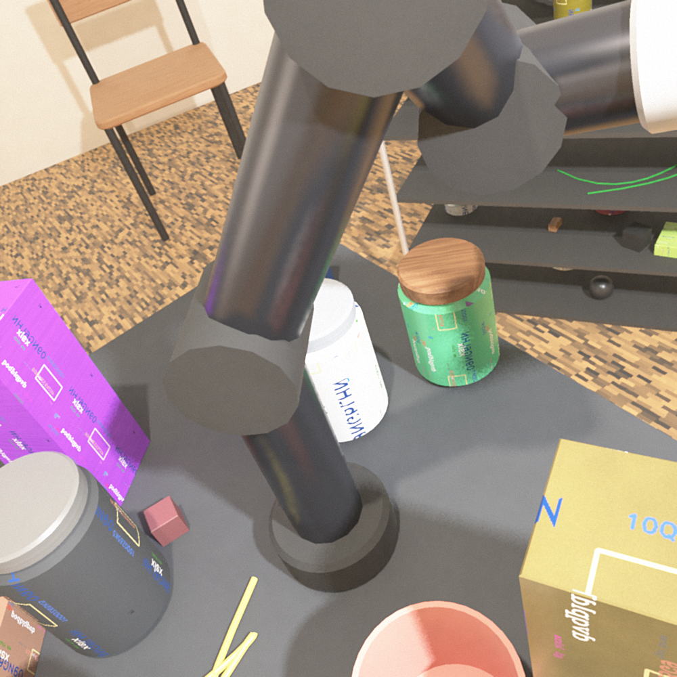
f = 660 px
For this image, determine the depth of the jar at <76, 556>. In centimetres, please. It's about 39.1 cm away.
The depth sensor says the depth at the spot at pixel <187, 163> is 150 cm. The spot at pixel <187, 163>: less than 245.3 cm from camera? Yes.
